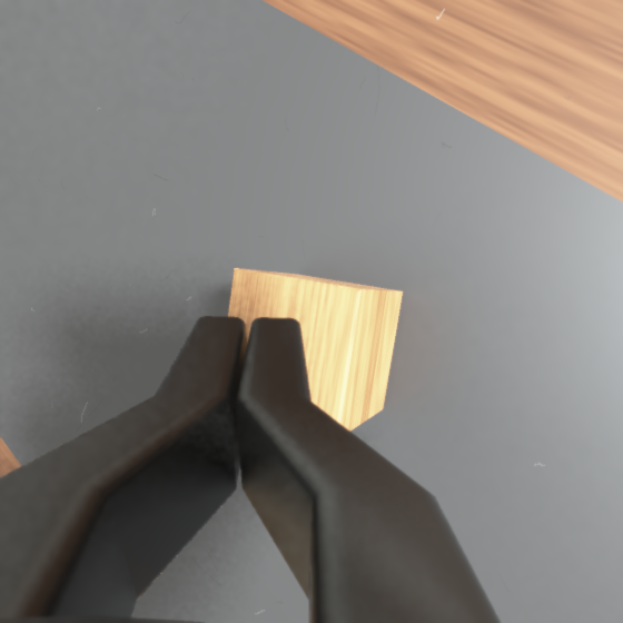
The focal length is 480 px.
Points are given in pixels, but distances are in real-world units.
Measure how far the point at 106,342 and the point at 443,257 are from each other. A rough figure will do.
13 cm.
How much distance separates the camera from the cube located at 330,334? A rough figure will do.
10 cm.
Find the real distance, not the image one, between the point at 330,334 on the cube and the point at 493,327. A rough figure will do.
4 cm.
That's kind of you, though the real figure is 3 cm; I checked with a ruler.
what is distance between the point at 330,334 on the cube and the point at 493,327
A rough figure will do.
3 cm.
